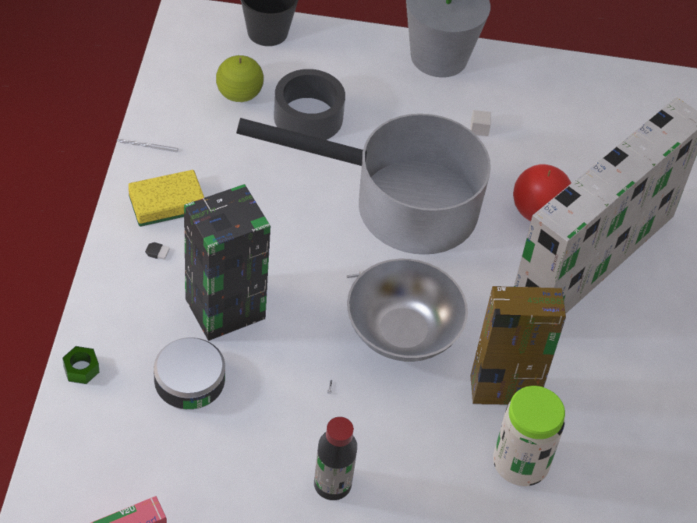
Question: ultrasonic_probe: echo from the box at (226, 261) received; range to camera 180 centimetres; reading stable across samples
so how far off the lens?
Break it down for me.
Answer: Distance from the camera = 180.0 cm, as given
So the depth is 180.0 cm.
